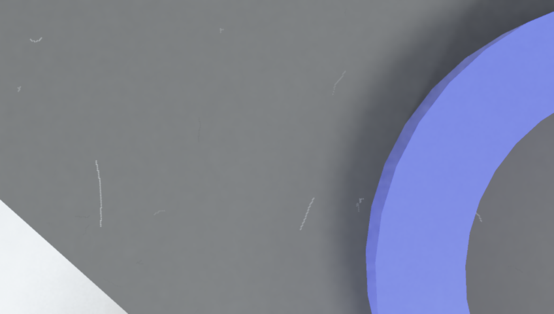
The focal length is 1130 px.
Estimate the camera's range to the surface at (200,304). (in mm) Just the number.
246
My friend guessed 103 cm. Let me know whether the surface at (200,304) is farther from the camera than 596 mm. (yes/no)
No
